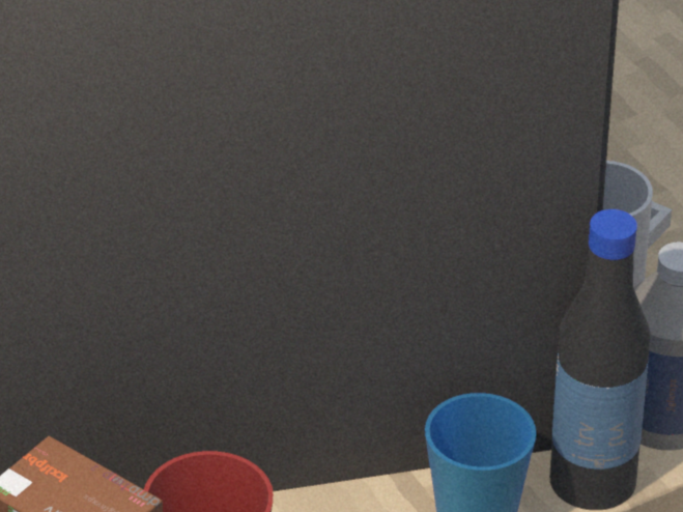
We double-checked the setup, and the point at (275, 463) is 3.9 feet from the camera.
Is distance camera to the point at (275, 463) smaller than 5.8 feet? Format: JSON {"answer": true}
